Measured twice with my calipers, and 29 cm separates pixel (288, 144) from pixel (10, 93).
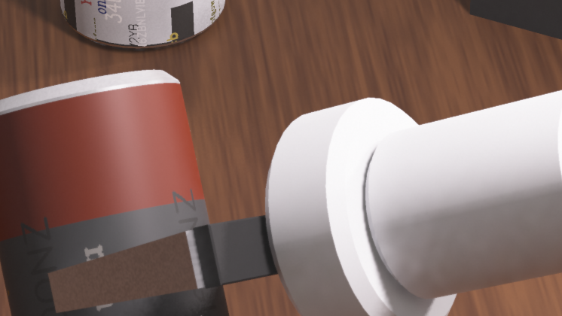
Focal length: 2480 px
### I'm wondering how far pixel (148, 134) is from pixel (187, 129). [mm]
17 mm

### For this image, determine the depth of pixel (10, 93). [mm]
807 mm

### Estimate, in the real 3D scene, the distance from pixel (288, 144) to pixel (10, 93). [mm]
290 mm

